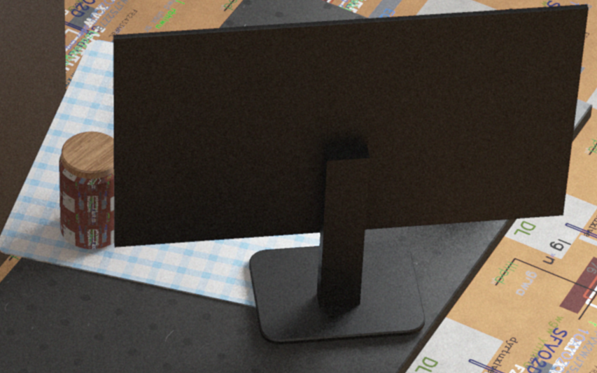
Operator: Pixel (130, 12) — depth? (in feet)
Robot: 19.8
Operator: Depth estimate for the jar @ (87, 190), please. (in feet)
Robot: 15.3
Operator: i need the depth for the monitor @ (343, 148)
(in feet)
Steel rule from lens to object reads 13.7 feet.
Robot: 13.7
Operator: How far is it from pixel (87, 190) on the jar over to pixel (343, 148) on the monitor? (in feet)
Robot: 1.1
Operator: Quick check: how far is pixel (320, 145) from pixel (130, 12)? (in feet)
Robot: 4.8
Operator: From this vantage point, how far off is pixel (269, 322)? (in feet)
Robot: 14.2
